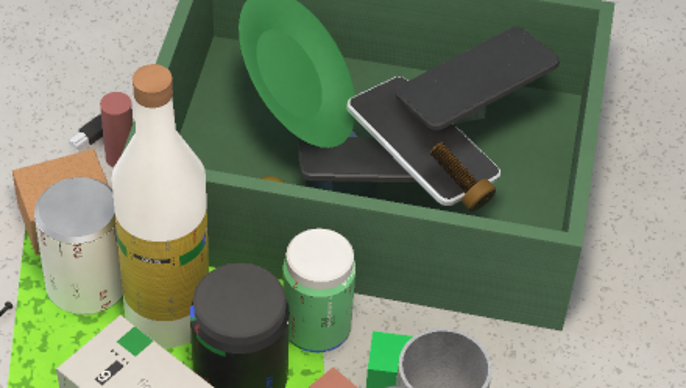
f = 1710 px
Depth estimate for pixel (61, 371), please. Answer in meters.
1.38
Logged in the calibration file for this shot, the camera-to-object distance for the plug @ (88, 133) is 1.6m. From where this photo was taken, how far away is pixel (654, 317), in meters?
1.5
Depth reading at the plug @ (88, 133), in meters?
1.6
